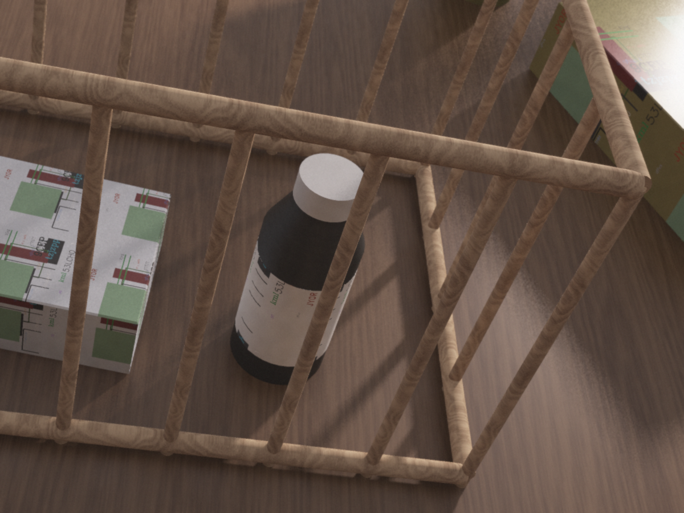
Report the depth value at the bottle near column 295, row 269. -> Approximately 47.5cm.
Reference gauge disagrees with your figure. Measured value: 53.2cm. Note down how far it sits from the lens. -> 53.2cm.
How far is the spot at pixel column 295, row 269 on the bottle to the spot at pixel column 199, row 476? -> Approximately 11.5cm.
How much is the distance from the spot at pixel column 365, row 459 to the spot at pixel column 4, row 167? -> Approximately 25.4cm.
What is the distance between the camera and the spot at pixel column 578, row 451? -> Approximately 61.6cm.
